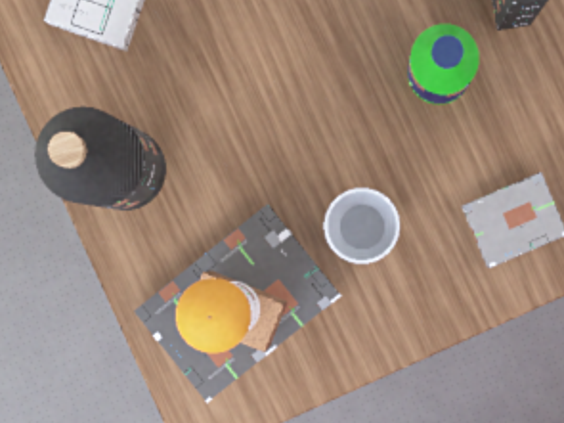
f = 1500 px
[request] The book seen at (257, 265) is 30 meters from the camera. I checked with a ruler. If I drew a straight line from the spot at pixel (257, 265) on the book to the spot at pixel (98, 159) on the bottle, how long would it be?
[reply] approximately 0.29 meters
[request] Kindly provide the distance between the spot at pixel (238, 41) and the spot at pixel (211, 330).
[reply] approximately 0.42 meters
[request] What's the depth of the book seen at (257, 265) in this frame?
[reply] About 1.57 meters, going by the photo. Is 30 meters a typo?
